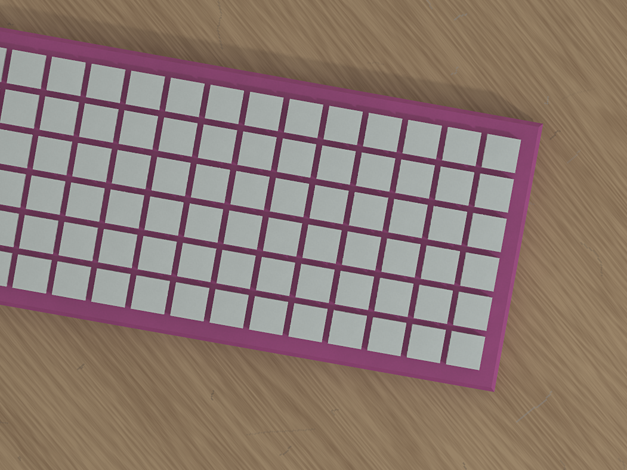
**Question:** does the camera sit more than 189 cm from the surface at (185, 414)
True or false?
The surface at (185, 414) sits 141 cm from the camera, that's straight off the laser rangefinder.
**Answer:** False

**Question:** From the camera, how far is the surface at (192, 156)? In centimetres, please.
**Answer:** 138

